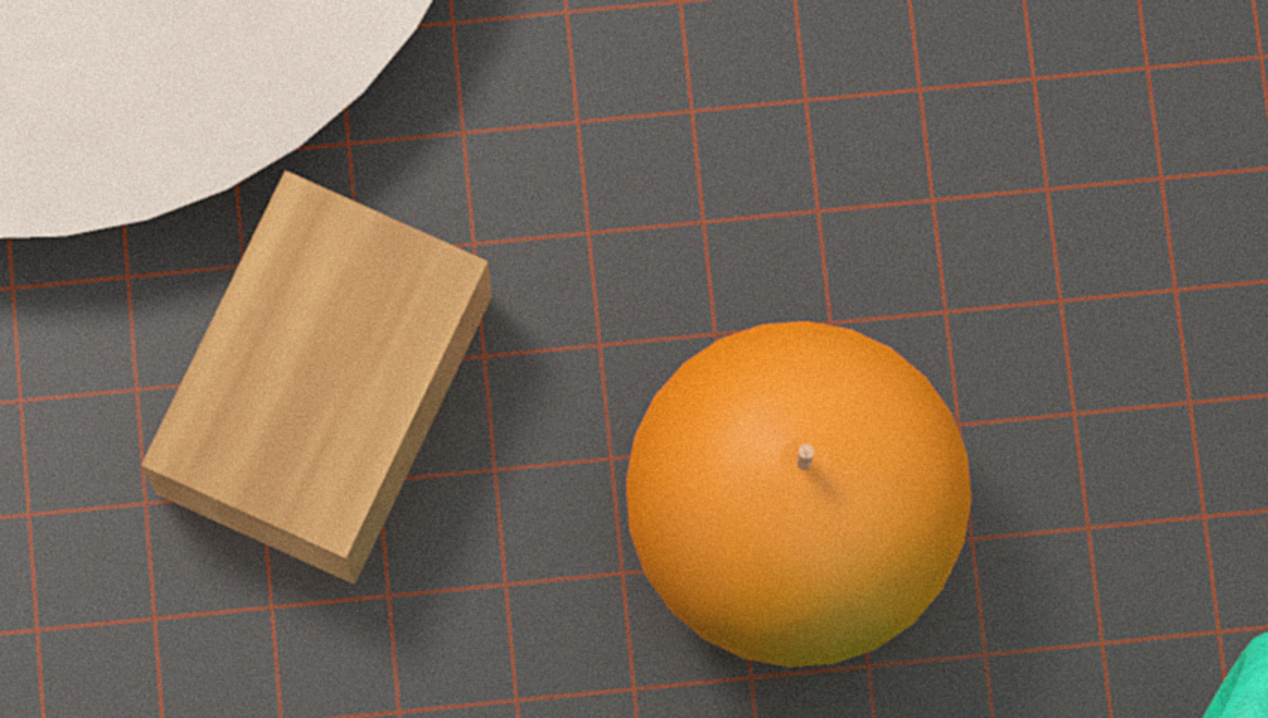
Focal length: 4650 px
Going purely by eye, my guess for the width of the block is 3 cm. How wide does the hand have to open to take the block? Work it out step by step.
Depth ~ 82.4 cm
Endpoints: (211, 324), (428, 428)
Apparent span = sqrt((428 - 211)**2 + (428 - 324)**2) = 241 px
Actual span = depth * apparent span / focal length = 82.4 * 241 / 4650 = 4.3 cm
